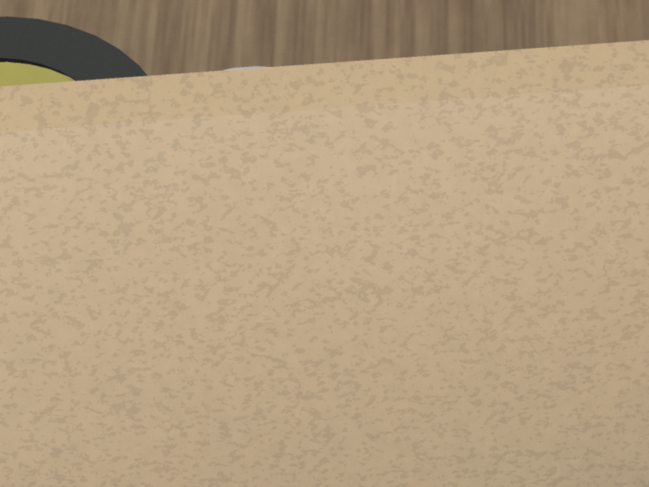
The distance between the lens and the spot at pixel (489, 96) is 52 cm.
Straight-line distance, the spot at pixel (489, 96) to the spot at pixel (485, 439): 12 cm.
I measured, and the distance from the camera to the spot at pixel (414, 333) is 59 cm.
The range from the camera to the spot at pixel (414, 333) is 59 cm.
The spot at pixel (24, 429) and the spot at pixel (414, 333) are 10 cm apart.
